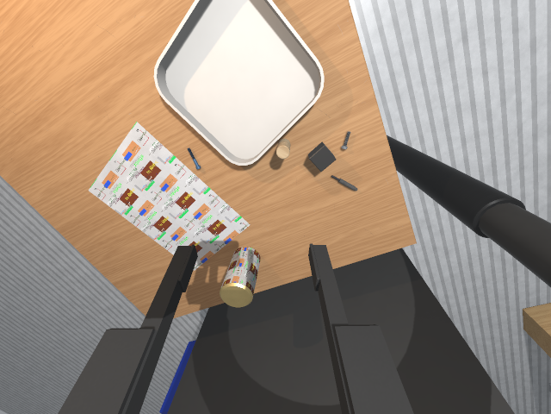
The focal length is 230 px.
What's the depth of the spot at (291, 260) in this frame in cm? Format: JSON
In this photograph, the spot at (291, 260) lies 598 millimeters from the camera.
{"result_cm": 59.8}
